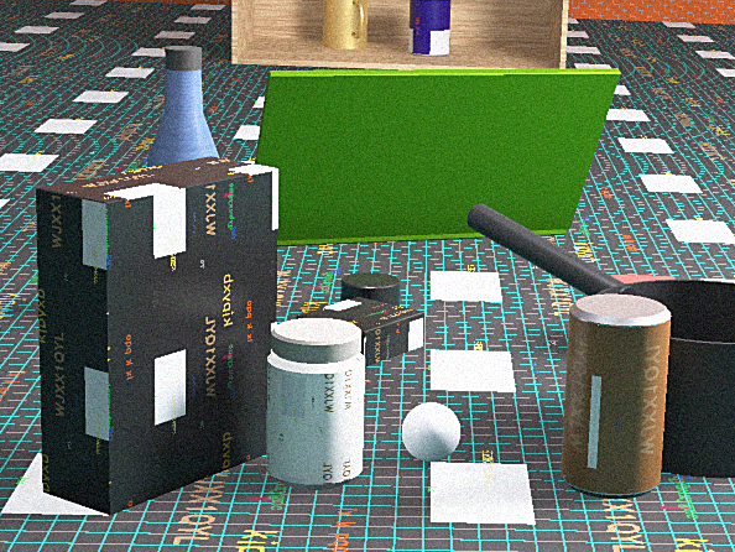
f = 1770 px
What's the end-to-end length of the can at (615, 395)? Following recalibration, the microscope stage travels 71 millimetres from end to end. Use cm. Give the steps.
Distance from the camera ≈ 114.9 cm
Endpoints: (610, 498), (620, 295)
Size in pixels = √((620 − 610)² + (498 − 295)²) = 203 px
True size = distance from the camera × size in pixels ÷ focal length = 114.9 × 203 ÷ 1770 = 13.2 cm
